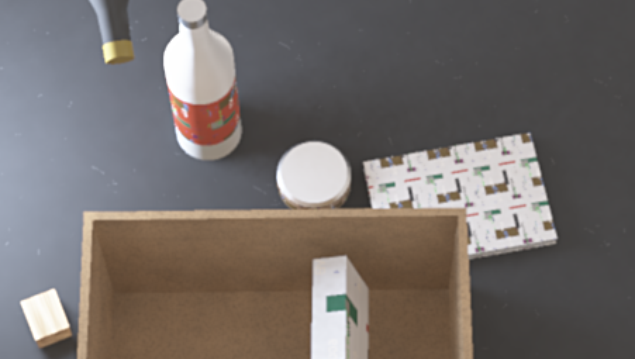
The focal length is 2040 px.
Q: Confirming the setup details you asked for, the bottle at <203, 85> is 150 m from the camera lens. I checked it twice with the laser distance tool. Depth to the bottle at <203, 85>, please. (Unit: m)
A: About 2.23 m, going by the photo. Is 150 m a typo?
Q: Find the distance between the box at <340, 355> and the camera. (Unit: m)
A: about 2.11 m
